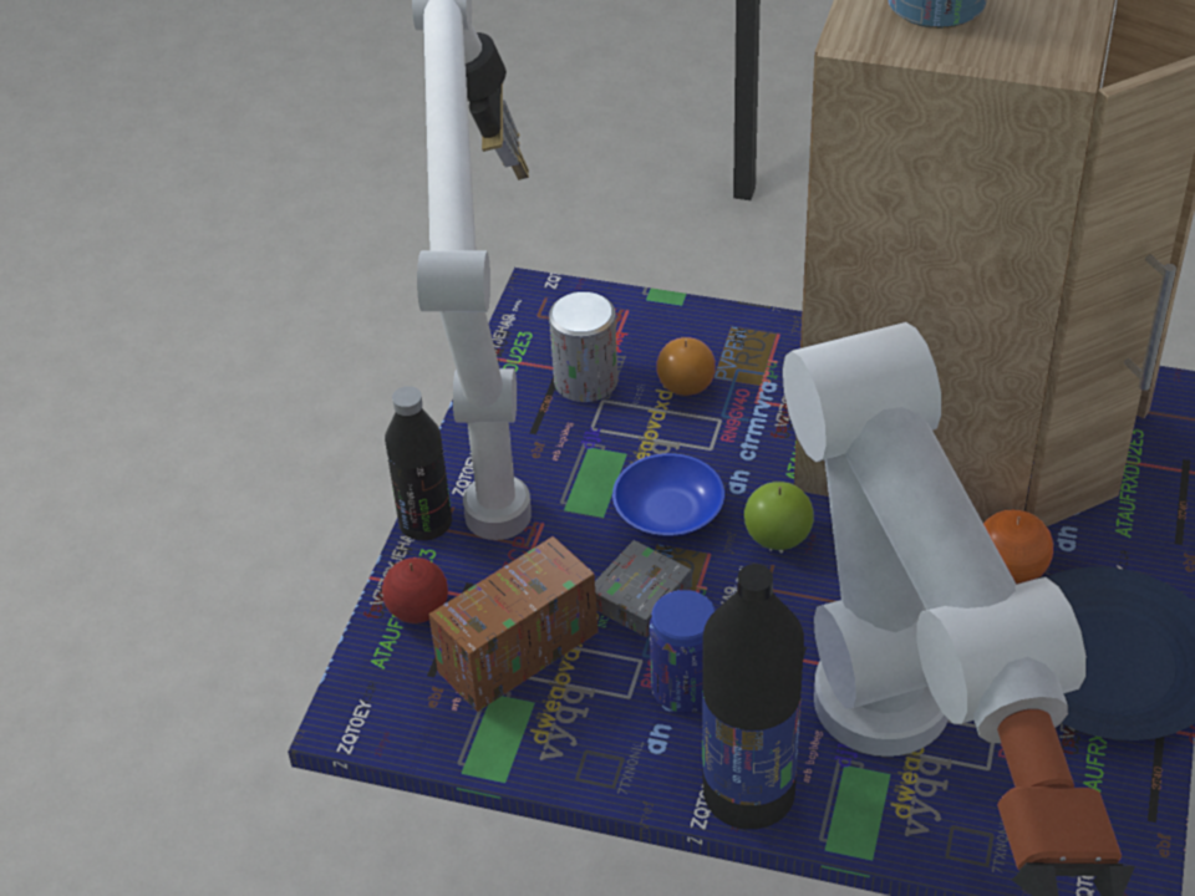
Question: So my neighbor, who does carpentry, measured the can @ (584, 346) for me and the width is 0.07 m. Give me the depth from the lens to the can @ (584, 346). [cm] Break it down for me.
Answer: Actual size ~ 7.0 cm (given)
Edges: (552, 348), (615, 345)
Apparent size = sqrt((615 - 552)**2 + (348 - 345)**2) = 63 px
Focal length ~ 1960 px
Distance from the camera = focal length * actual size / apparent size = 1960 * 7.0 / 63 = 217.8 cm
